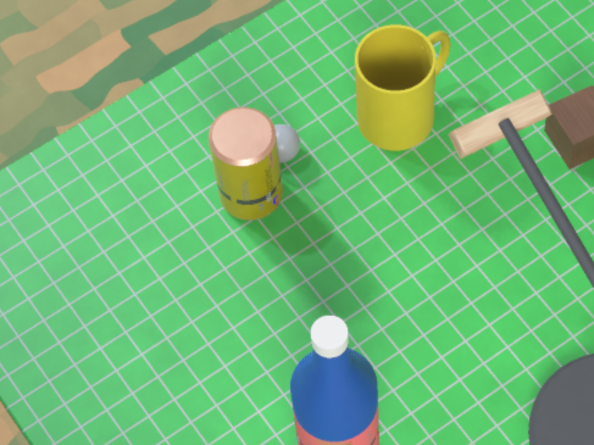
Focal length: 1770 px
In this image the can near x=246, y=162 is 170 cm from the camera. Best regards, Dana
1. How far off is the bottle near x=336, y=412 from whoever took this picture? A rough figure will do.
149 cm
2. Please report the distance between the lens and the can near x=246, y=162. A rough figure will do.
170 cm
